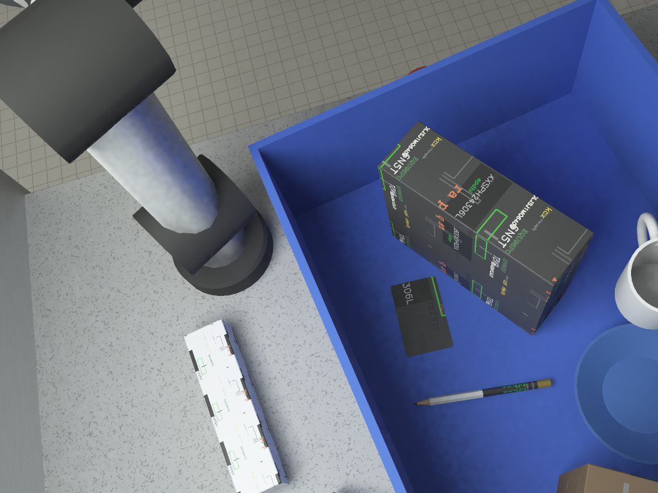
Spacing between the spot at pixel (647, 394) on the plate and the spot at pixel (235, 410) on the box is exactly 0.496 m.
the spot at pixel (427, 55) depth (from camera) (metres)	2.087
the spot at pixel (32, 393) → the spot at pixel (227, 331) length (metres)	0.278
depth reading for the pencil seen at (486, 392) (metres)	0.806
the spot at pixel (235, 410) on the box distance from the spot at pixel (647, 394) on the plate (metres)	0.496
